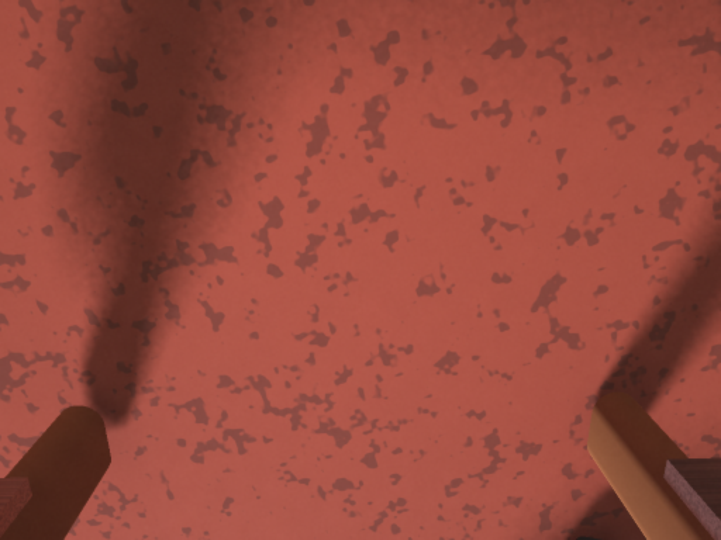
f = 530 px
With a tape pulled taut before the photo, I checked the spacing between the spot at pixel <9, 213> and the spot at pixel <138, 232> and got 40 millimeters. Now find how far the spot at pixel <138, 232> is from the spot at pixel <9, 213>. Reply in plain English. I get 40 millimeters.
